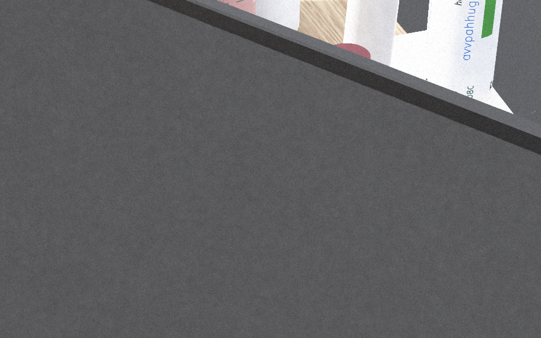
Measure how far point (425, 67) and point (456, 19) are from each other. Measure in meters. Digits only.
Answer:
0.075
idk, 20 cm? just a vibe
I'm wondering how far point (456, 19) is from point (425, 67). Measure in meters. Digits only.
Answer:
0.075
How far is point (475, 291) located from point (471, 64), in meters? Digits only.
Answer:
0.775
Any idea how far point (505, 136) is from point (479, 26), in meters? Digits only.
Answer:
0.798
